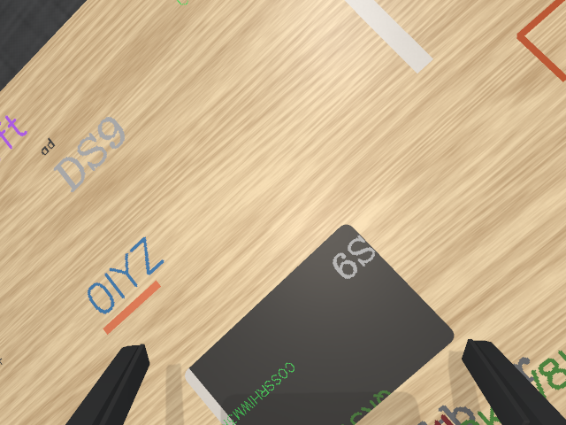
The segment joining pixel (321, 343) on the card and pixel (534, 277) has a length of 3 inches.
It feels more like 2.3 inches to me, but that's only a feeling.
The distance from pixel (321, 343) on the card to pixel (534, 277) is 3 inches.
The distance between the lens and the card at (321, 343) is 4.4 inches.
